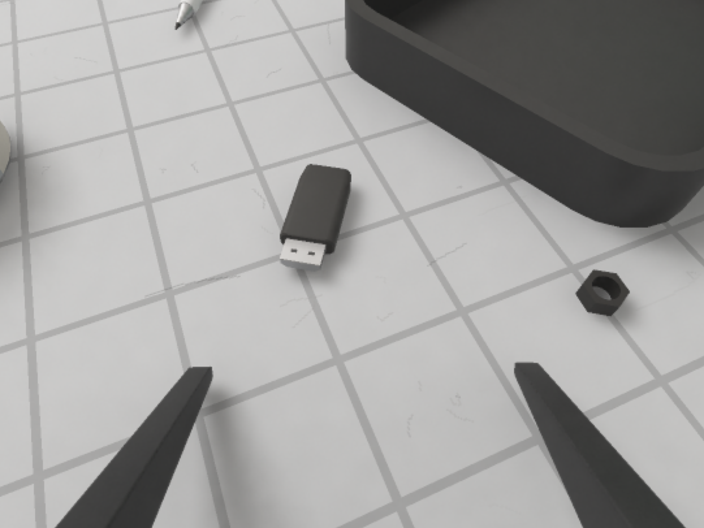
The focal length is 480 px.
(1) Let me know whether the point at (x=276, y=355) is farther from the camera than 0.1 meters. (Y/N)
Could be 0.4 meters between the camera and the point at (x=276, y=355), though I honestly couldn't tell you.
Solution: Y
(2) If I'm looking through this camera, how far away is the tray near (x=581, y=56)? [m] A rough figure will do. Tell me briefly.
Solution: I'd estimate 0.23 meters.
